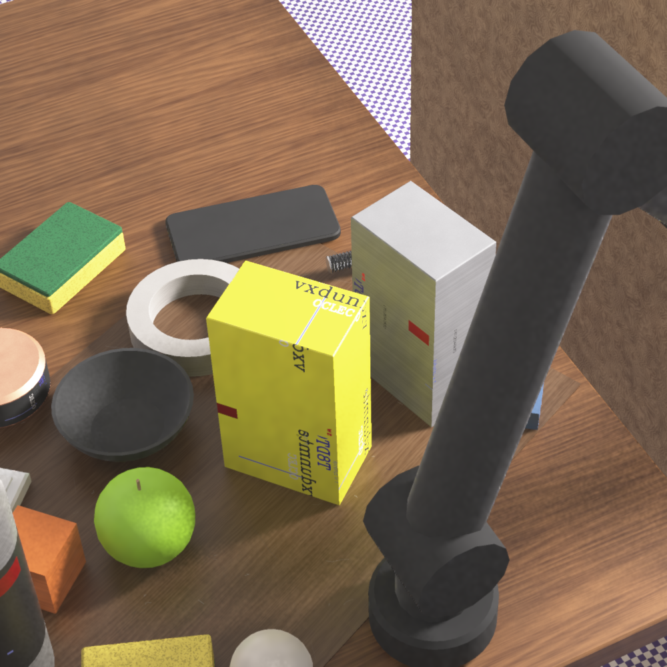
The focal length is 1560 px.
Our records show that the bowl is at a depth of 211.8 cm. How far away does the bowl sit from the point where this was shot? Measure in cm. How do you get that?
Depth = 211.8 cm (as stated)
There's nothing to calculate: the depth is 211.8 cm.
